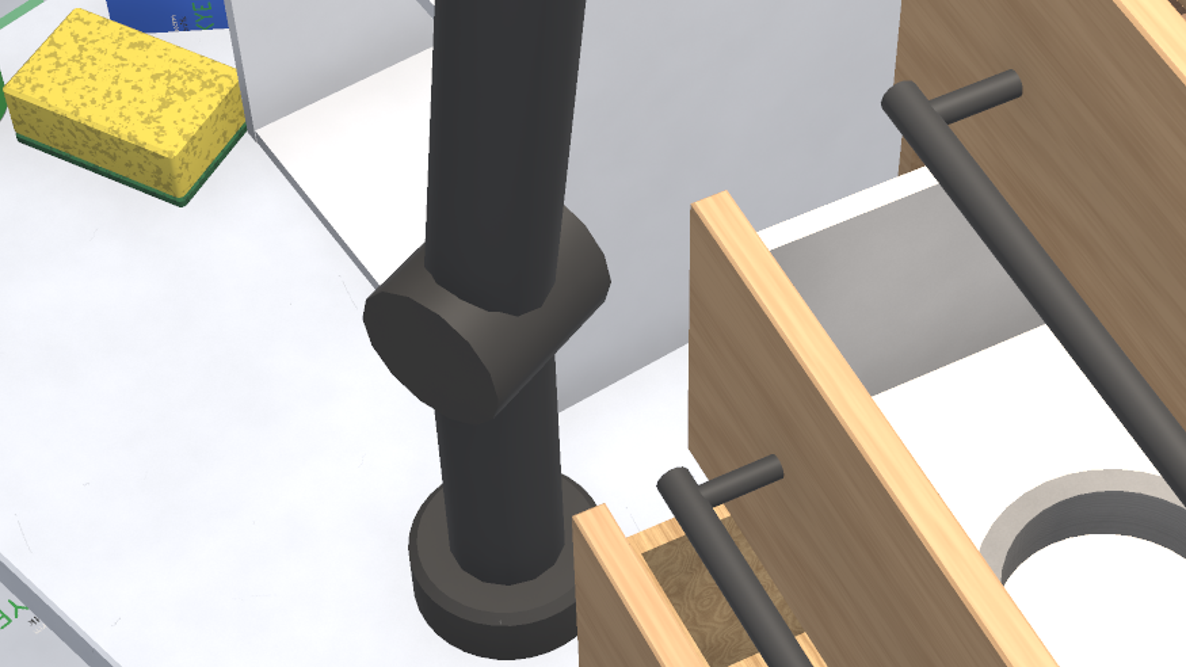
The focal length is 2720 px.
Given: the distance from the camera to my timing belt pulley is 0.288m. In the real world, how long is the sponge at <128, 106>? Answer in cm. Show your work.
Depth ≈ 131.4 cm
Edges: (24, 63), (231, 147)
Span in the image = √((231 − 24)² + (147 − 63)²) = 223 px
Physical span = depth × span in the image / focal length = 131.4 × 223 / 2720 = 10.8 cm
